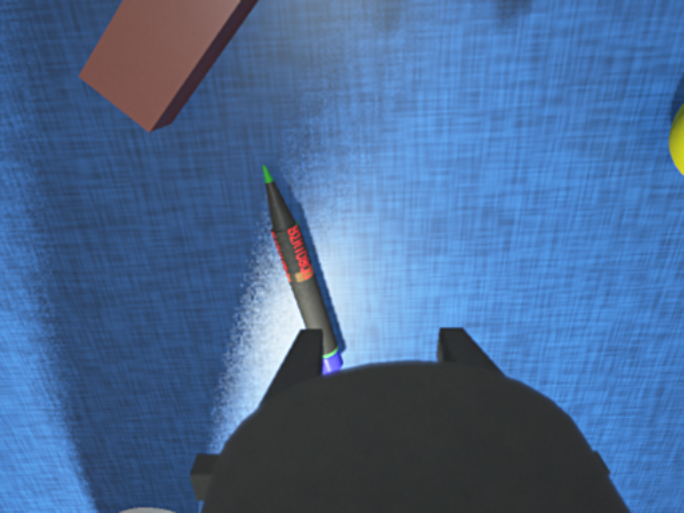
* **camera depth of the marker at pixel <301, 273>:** 23.1 cm.
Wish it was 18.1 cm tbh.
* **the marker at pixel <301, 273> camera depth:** 23.1 cm.
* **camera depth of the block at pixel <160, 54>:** 17.3 cm.
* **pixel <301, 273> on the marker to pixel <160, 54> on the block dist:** 12.2 cm.
